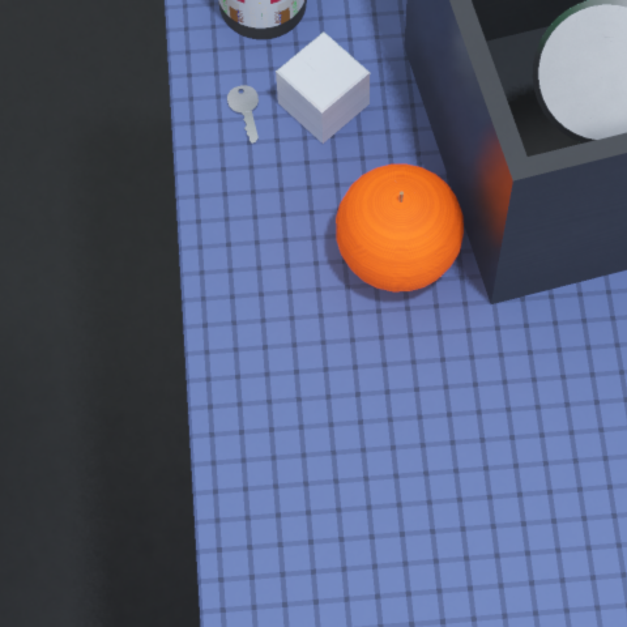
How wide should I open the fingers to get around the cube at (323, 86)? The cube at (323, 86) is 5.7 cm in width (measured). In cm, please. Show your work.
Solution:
Actual size ≈ 5.7 cm (your figure)
So the width is 5.7 cm.
